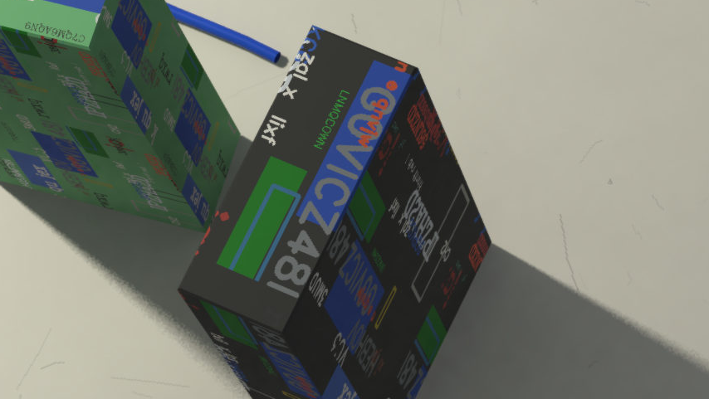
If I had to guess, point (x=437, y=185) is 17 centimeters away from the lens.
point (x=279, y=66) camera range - 137 centimeters
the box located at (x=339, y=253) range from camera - 117 centimeters
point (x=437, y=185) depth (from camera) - 124 centimeters
